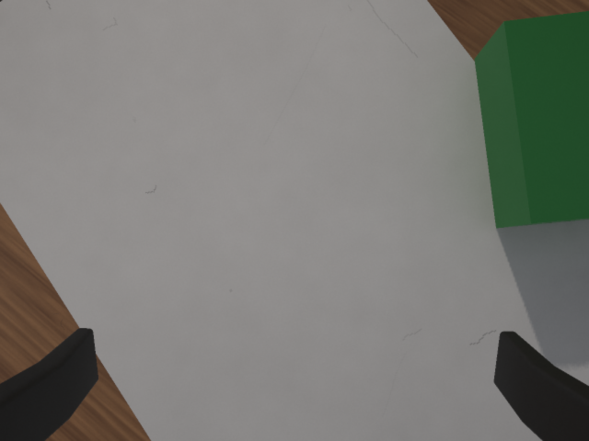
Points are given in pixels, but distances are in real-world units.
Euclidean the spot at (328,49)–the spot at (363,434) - 0.18 metres
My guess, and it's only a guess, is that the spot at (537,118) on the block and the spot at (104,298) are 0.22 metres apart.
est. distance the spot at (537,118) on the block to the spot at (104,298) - 0.2 metres
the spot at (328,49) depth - 0.22 metres
